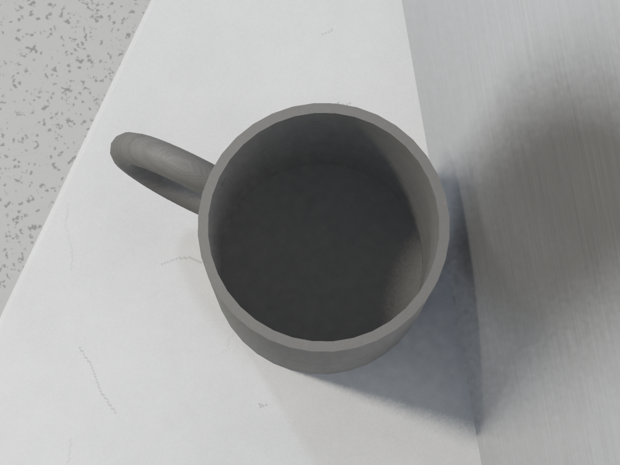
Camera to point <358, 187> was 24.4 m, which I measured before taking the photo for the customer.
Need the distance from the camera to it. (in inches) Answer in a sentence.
That 24.4 m doesn't fit this picture. I'd estimate 24.4 inches.
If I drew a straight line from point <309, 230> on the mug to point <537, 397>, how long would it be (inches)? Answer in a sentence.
It comes to 7.2 inches.
